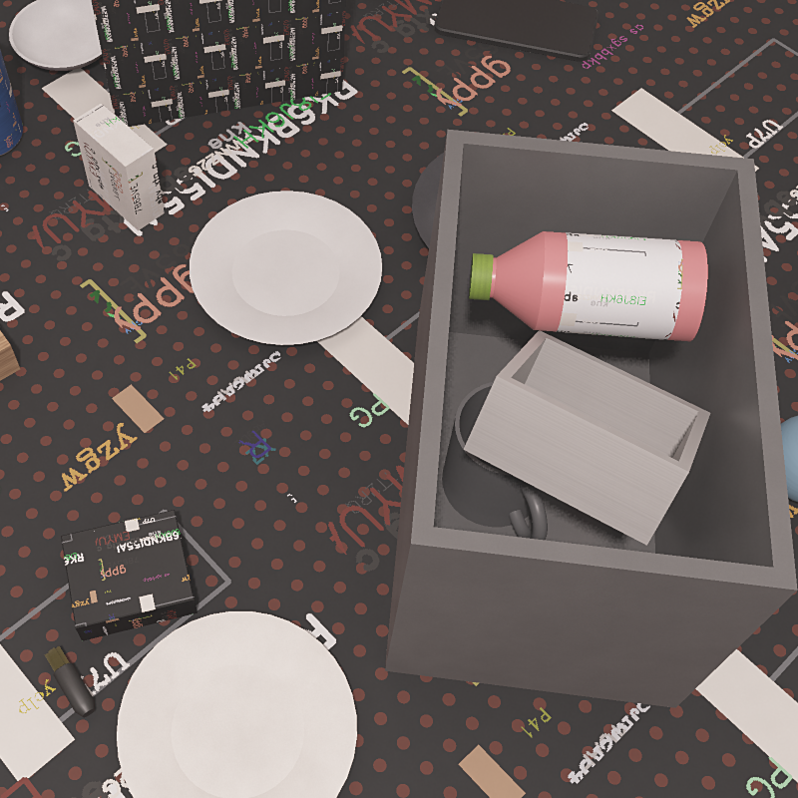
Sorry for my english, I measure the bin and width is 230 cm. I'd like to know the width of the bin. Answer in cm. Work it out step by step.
230 cm can't be right, so I'll go by the picture.
Distance ~ 64.1 cm
Opposite edges: (492, 386), (682, 481)
Span in pixels = sqrt((682 - 492)**2 + (481 - 386)**2) = 212 px
Focal length ~ 1120 px
True span = distance * span in pixels / focal length = 64.1 * 212 / 1120 = 12.1 cm
